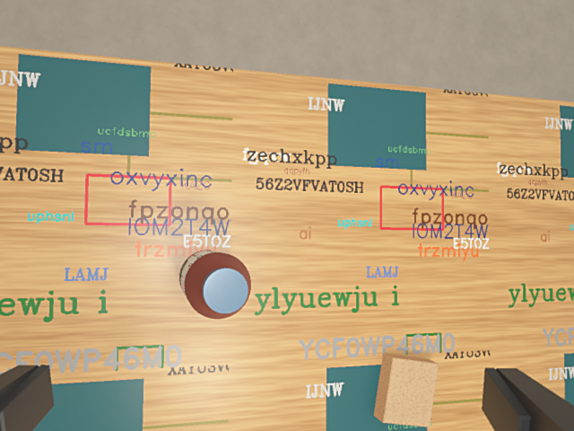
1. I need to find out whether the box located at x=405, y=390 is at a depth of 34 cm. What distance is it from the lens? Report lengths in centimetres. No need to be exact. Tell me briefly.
Estimated at 48 cm.
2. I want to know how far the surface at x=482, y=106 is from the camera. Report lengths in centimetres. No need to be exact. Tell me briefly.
Estimated at 54 cm.
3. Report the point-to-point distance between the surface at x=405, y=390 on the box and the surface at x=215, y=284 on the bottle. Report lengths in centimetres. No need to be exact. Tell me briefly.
~25 cm
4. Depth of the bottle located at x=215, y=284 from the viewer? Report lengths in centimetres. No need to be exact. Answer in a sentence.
The depth is 33 cm.
